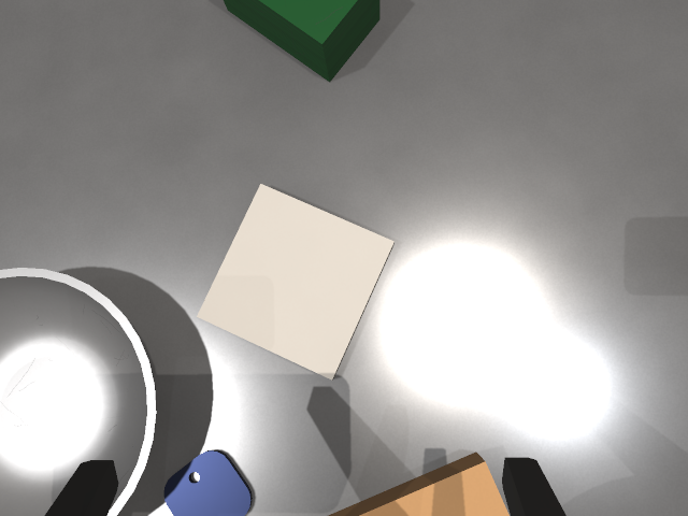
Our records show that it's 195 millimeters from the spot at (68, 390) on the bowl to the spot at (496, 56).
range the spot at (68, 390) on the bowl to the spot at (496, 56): 195 millimeters
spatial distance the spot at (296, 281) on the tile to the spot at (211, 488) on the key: 76 millimeters
